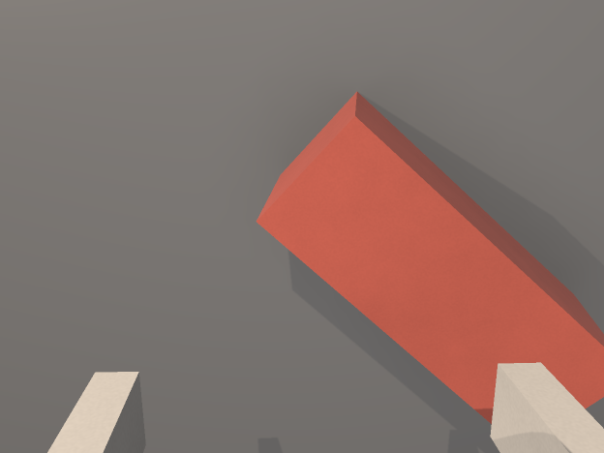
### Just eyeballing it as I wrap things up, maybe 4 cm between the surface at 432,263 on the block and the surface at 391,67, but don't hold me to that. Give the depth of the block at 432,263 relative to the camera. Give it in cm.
18.2 centimetres.

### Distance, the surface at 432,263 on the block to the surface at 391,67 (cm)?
8.4 centimetres.

